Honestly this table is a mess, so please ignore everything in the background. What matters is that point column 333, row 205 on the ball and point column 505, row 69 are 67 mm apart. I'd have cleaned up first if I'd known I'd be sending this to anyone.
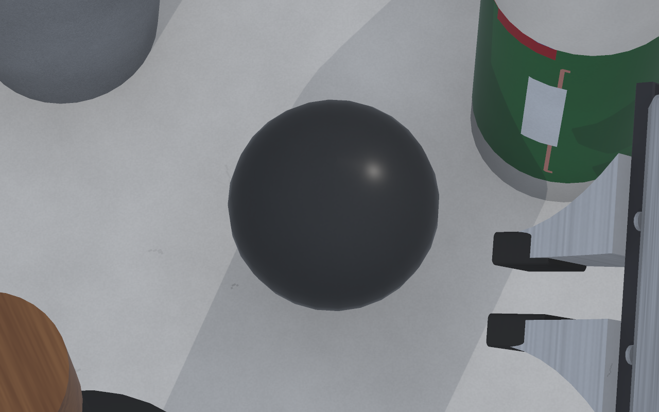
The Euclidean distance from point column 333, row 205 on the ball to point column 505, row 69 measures 67 mm.
